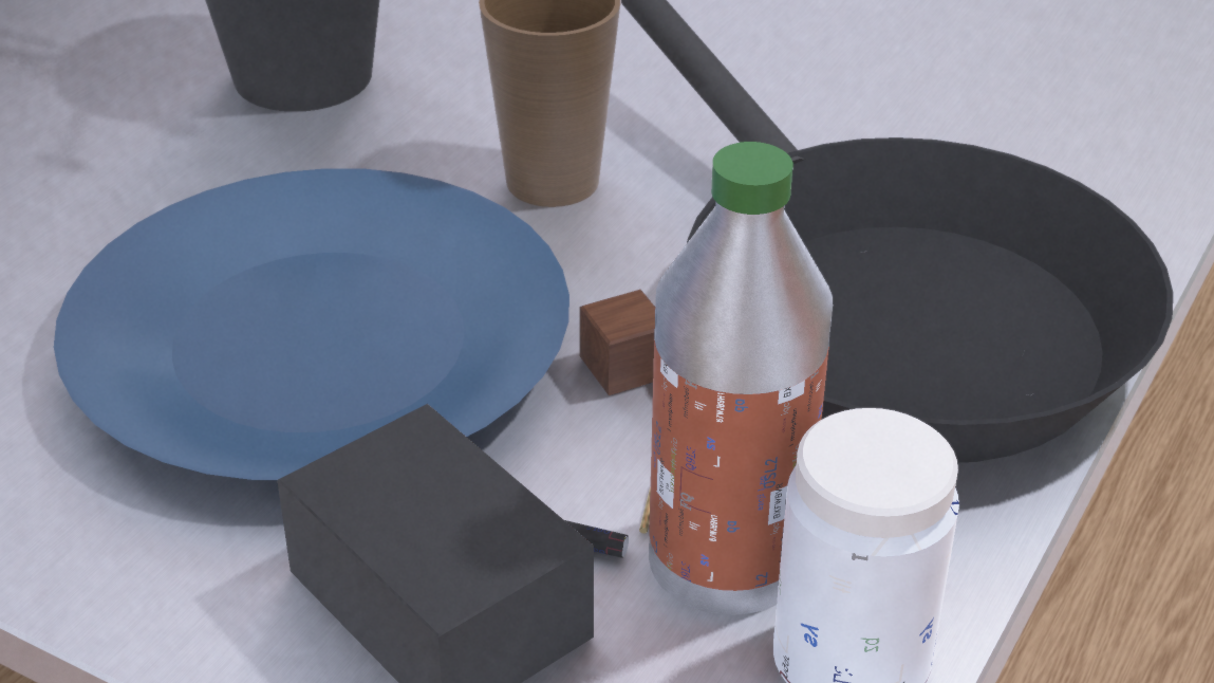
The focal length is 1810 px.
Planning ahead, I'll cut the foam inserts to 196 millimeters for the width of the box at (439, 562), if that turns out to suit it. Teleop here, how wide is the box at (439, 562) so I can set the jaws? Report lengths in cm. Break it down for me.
Distance ≈ 75.9 cm
Edge pixels: (336, 449), (547, 666)
Size in the image = √((547 − 336)² + (666 − 449)²) = 303 px
Actual size = distance × size in the image ÷ focal length = 75.9 × 303 ÷ 1810 = 12.7 cm
